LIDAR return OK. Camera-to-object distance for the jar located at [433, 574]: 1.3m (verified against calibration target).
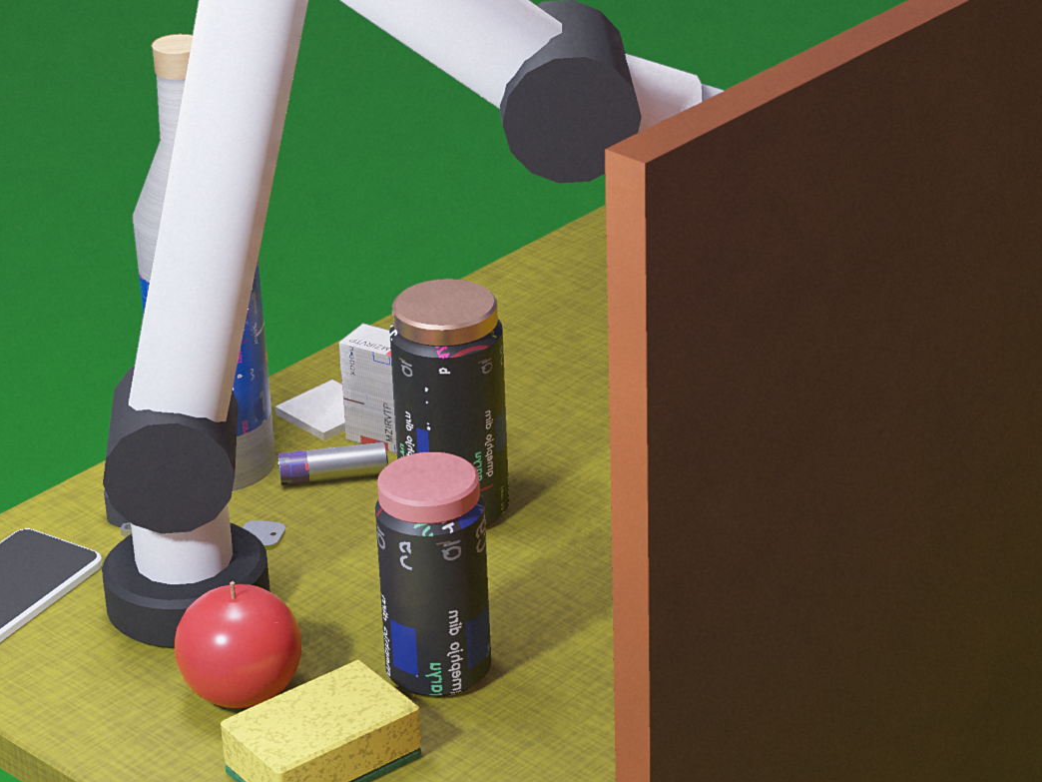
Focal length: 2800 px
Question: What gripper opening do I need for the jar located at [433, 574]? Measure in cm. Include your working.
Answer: Distance = 130.0 cm (as stated)
Edge pixels: (379, 577), (488, 572)
Apparent span = √((488 − 379)² + (577 − 572)²) = 109 px
Real span = distance × apparent span ÷ focal length = 130.0 × 109 ÷ 2800 = 5.1 cm
